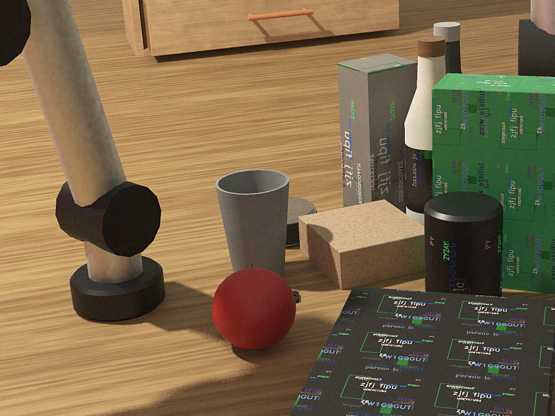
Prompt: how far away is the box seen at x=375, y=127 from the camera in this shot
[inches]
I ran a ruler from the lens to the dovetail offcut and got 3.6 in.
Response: 45.9 in

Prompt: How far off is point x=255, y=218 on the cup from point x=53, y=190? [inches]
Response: 18.2 in

